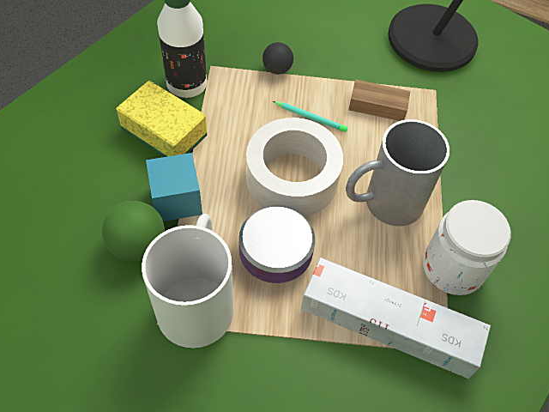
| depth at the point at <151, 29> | 90.8 centimeters |
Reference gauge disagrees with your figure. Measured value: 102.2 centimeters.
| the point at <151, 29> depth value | 102.2 centimeters |
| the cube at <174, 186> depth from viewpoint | 79 centimeters |
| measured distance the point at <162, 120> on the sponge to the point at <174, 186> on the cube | 12 centimeters |
